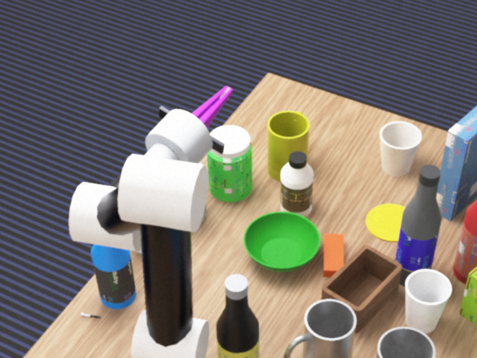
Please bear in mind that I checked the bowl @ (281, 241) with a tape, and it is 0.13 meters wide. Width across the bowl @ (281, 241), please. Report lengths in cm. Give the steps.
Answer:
Actual span ≈ 13.0 cm (as stated)
No estimate is needed, so the answer is 13.0 cm.
